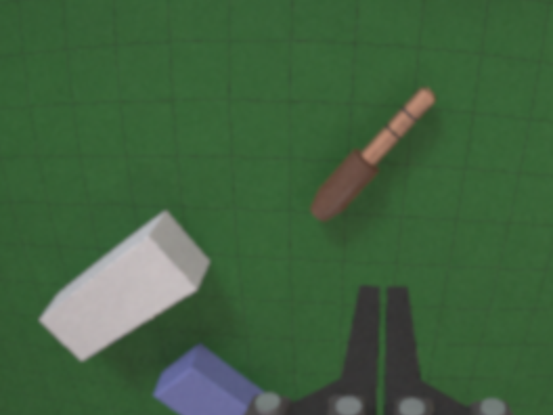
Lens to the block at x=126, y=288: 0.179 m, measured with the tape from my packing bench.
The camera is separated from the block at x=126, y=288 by 0.179 m.
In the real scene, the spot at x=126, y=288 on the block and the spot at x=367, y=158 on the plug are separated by 0.097 m, point to point.
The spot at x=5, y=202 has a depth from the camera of 0.194 m.
